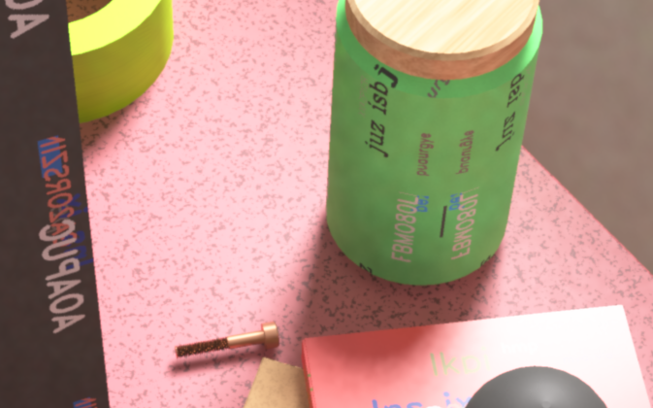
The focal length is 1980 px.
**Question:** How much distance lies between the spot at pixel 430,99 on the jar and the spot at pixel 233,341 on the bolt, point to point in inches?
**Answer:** 5.8in

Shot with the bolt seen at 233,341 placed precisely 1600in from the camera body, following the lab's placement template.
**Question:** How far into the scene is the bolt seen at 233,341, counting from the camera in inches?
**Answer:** That 1600in doesn't fit this picture. I'd estimate 33.1in.

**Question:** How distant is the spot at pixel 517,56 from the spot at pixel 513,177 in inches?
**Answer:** 3.4in

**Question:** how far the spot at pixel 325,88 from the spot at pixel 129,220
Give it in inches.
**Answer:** 4.7in

